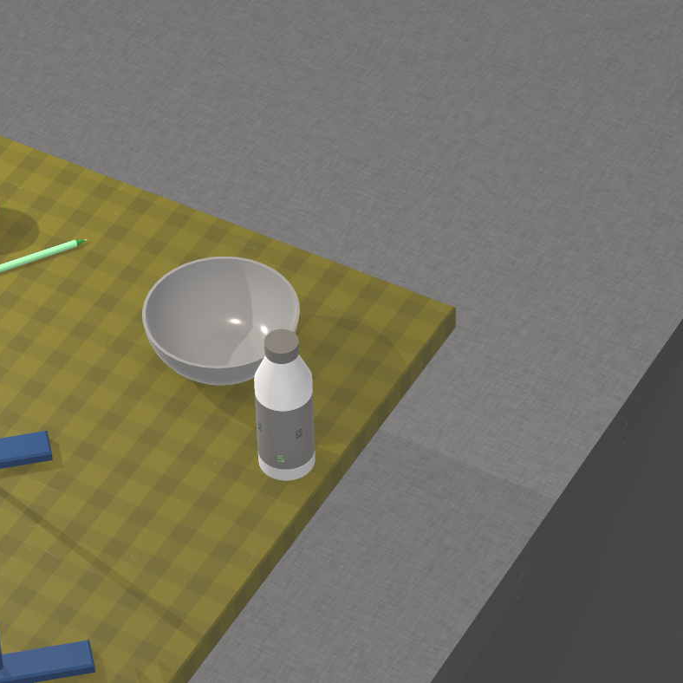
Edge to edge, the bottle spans 0.05 m.
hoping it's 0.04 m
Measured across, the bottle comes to 0.05 m.
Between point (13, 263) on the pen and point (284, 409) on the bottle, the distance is 0.39 m.
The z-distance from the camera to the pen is 3.17 m.
